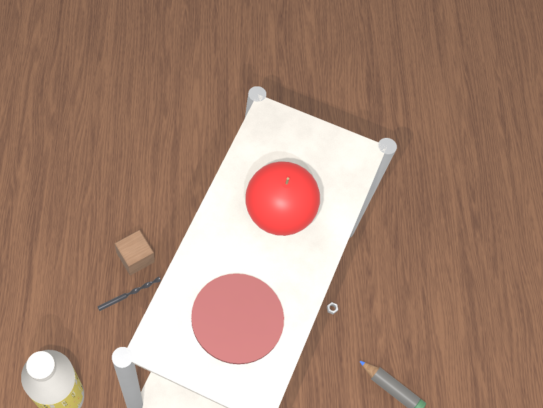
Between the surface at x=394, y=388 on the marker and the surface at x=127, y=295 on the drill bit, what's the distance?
35.9 cm
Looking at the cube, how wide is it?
4.2 cm
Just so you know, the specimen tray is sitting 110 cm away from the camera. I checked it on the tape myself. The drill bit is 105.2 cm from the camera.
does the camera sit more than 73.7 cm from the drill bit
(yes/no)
yes
